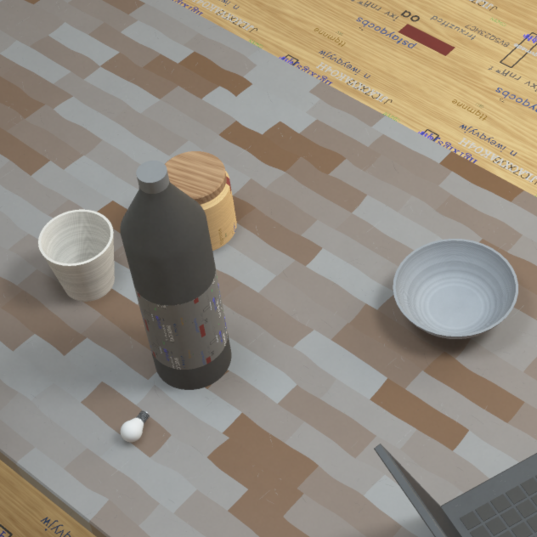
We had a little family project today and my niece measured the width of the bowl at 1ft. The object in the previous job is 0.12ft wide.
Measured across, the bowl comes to 1ft.
